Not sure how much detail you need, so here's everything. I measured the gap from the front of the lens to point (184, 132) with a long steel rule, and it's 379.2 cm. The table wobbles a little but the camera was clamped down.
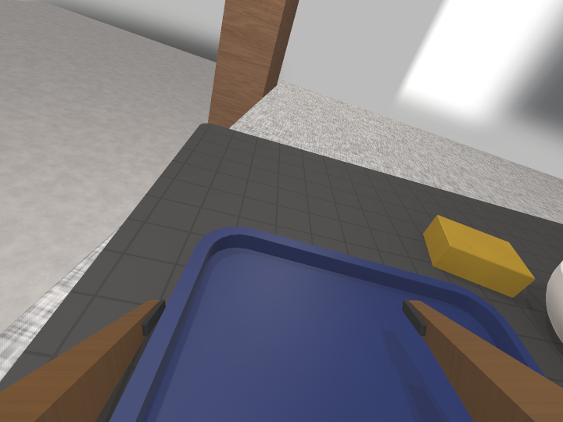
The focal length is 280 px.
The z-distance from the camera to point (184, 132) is 379.2 cm.
